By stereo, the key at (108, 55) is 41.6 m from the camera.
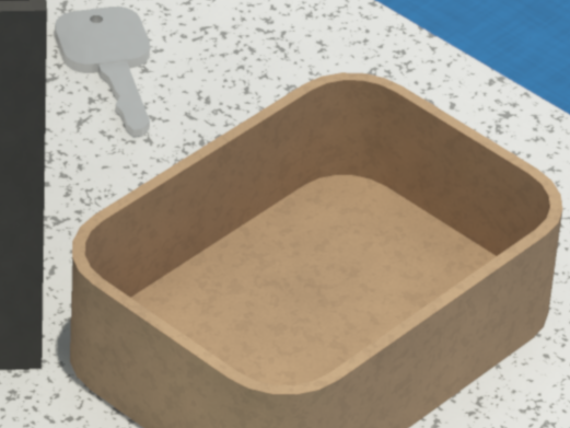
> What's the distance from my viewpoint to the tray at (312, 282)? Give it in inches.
About 38.8 inches.
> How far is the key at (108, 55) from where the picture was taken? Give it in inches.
41.6 m can't be right. It looks like about 41.6 inches.
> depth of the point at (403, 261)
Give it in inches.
About 39.1 inches.
